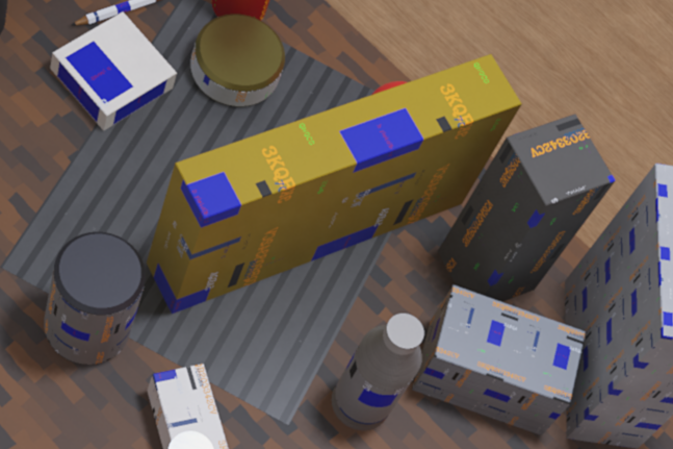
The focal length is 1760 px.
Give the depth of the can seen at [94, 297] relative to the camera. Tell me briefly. 1.4 meters.
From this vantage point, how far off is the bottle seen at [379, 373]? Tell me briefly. Approximately 1.41 meters.
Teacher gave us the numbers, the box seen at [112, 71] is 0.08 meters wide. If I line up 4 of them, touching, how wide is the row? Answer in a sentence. That would be 0.32 meters.
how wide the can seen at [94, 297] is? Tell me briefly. 0.07 meters
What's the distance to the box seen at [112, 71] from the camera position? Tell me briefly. 1.49 meters.
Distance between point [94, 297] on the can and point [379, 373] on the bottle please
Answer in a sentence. It comes to 0.22 meters.
